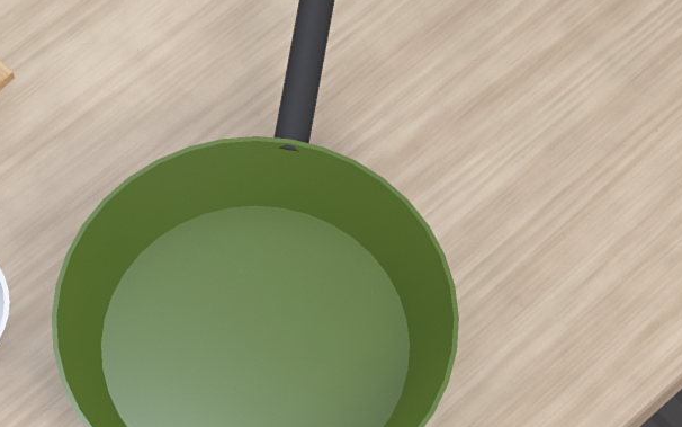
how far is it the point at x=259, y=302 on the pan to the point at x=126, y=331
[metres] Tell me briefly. approx 0.08 m
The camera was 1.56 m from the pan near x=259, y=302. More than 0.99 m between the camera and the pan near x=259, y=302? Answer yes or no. Yes.
